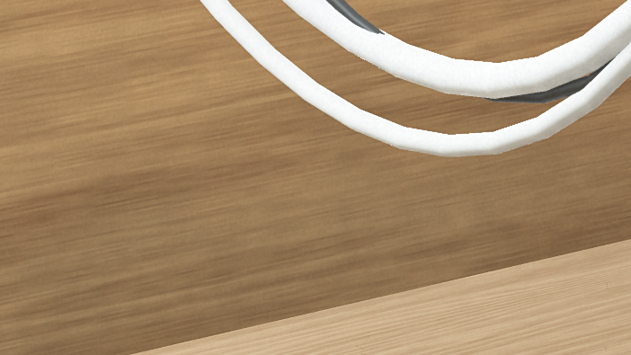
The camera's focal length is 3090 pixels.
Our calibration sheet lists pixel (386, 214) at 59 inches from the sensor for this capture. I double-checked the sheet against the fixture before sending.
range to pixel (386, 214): 59 inches.
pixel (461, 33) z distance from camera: 58.5 inches.
